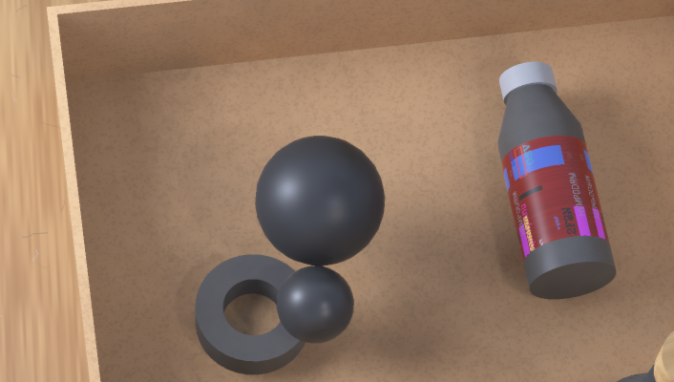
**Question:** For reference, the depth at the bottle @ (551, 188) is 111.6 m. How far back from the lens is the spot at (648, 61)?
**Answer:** 120.9 cm.

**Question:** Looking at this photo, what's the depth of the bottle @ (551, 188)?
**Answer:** Roughly 111.6 cm. The 111.6 m figure must have the wrong number or unit.

